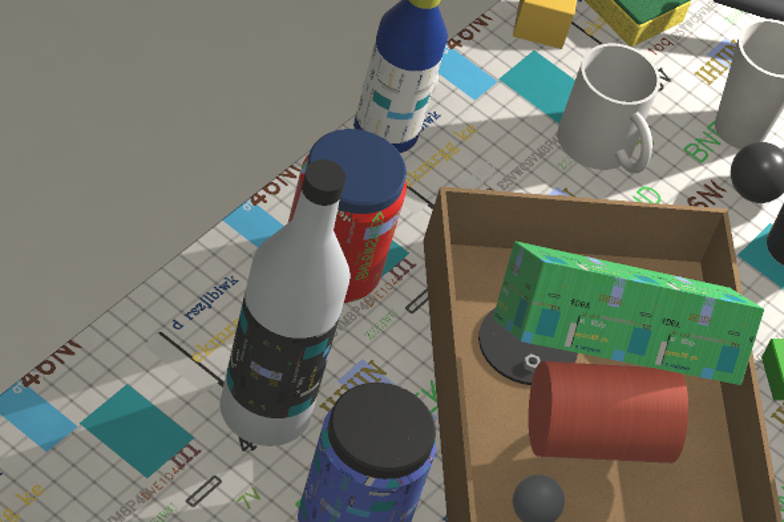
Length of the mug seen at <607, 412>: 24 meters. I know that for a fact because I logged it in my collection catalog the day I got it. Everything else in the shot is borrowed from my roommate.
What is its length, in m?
It looks closer to 0.13 meters, so I'd double-check that 24 meters.
